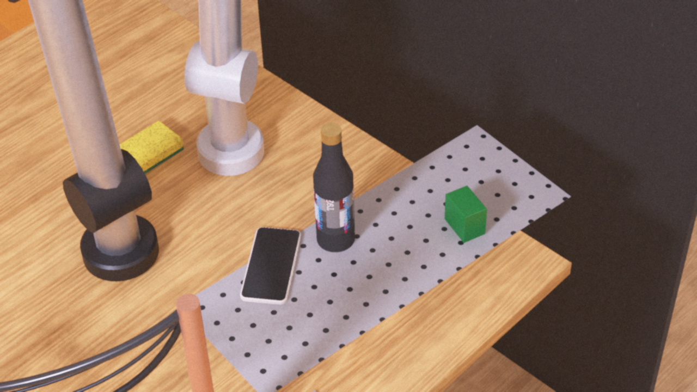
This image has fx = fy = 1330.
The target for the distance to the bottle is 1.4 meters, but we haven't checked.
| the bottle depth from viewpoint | 1.95 meters |
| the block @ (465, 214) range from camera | 2.02 meters |
